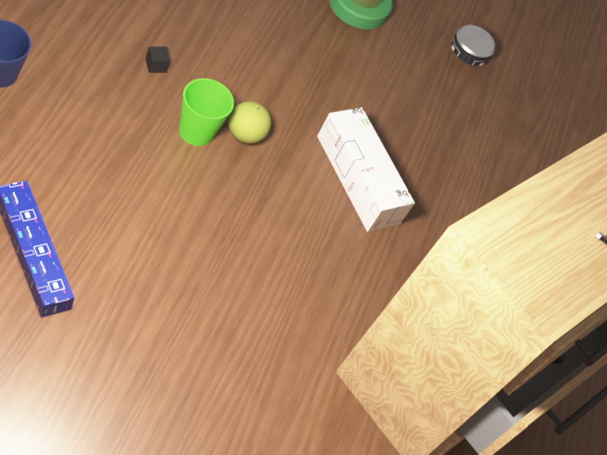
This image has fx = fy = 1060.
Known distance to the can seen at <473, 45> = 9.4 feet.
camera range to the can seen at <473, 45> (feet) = 9.4
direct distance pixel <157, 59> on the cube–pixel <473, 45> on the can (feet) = 2.9
